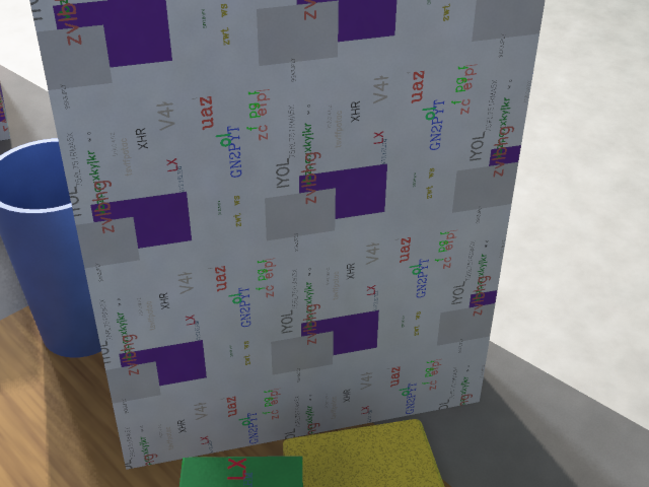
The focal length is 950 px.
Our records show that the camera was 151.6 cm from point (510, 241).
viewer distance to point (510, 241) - 151.6 cm
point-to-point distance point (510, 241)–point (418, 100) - 121.7 cm
